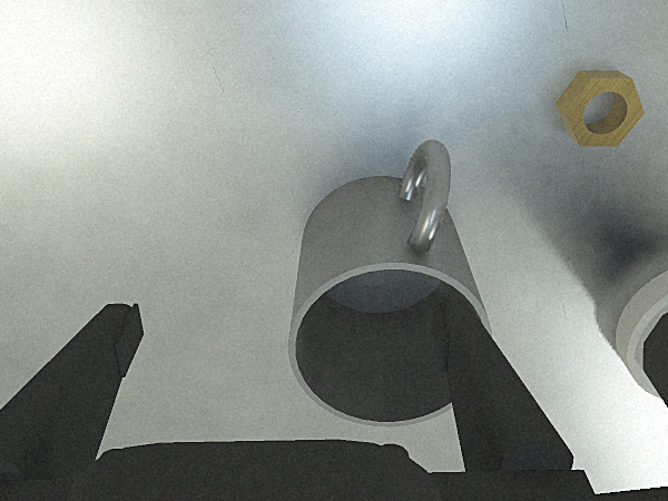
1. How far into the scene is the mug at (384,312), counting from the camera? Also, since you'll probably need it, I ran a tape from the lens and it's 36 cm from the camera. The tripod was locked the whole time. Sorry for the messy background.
The camera is 36 cm from the mug at (384,312).
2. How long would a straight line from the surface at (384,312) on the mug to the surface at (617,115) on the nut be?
It comes to 16.2 cm.
